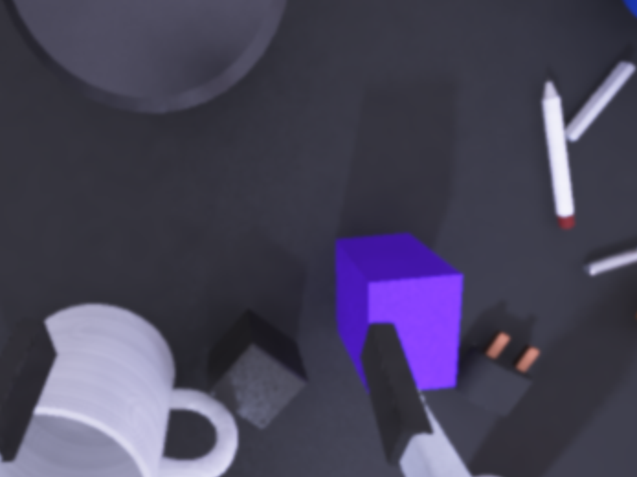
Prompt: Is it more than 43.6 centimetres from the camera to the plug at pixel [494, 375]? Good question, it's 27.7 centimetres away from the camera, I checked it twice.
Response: No.

